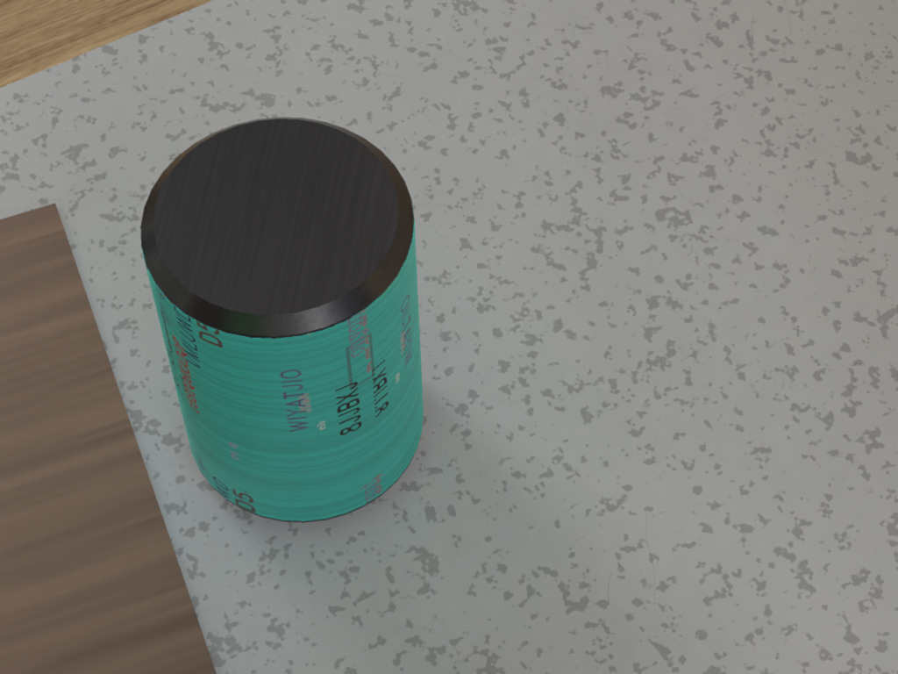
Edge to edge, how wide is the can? 0.072 meters
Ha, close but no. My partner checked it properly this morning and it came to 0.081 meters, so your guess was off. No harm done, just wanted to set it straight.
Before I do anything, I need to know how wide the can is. 0.081 meters
